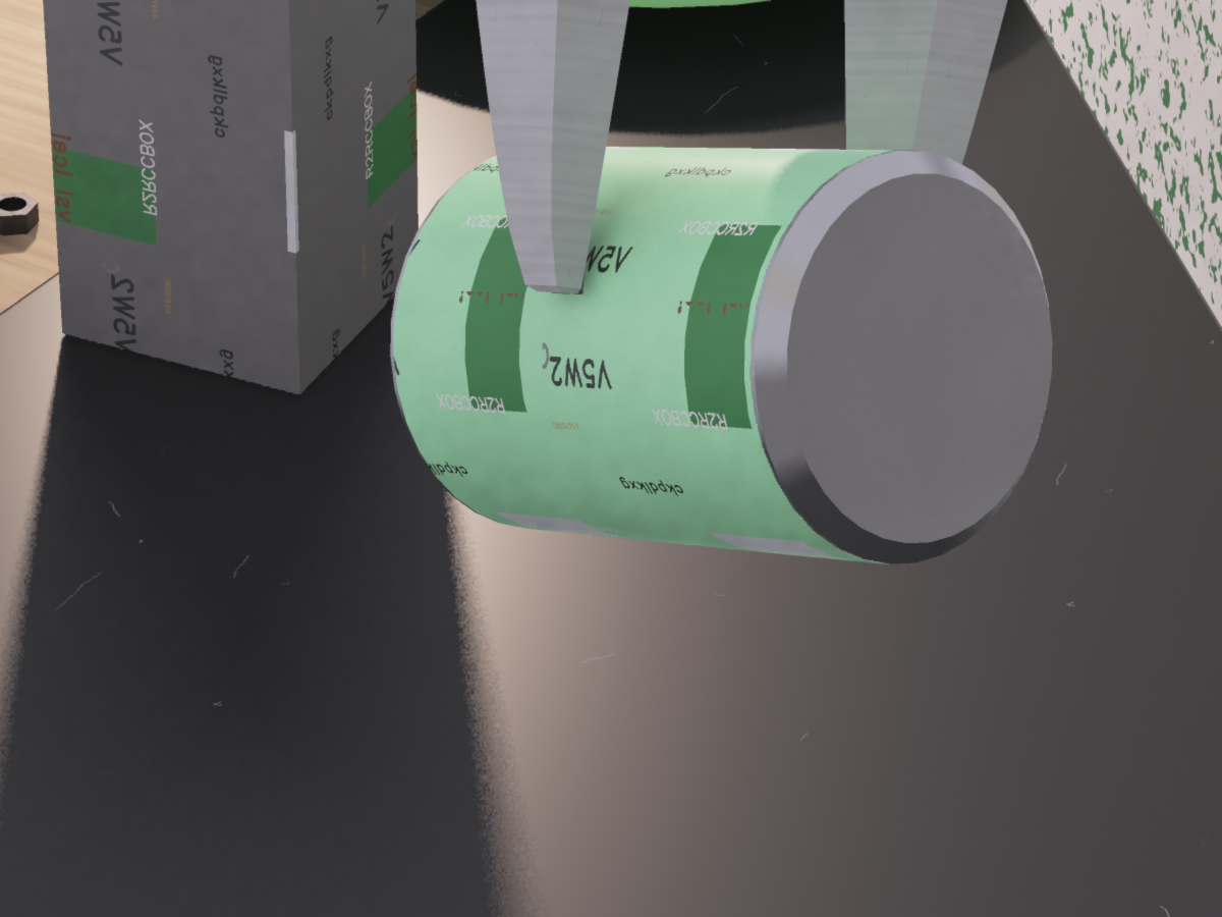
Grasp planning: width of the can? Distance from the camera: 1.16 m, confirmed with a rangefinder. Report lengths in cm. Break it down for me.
Depth ≈ 116.0 cm (as stated)
Opposite edges: (719, 547), (723, 148)
Size in the image = sqrt((723 - 719)^2 + (547 - 148)^2) = 399 px
Focal length ≈ 5120 px
Actual size = depth * size in the image / focal length = 116.0 * 399 / 5120 = 9.0 cm
